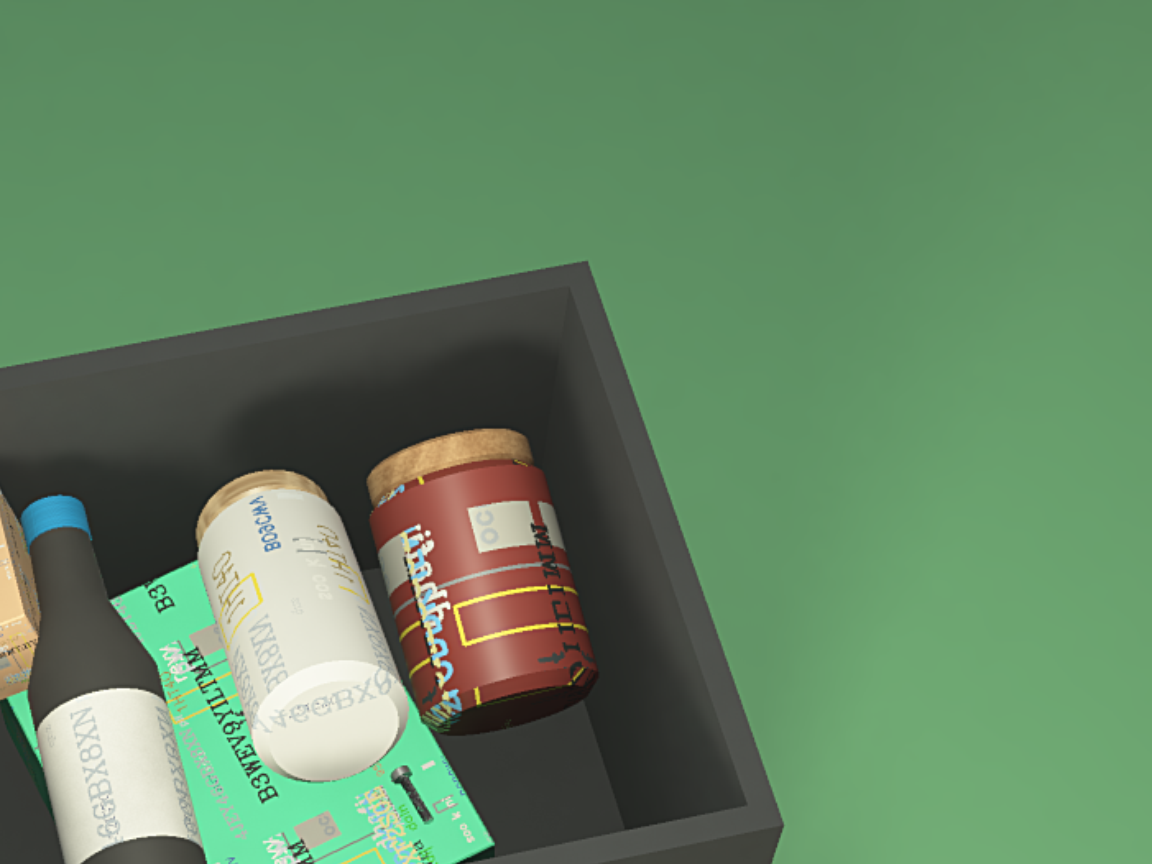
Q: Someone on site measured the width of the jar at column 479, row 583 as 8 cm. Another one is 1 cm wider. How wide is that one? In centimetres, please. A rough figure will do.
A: 9 cm
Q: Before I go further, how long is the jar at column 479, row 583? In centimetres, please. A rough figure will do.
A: 13 cm
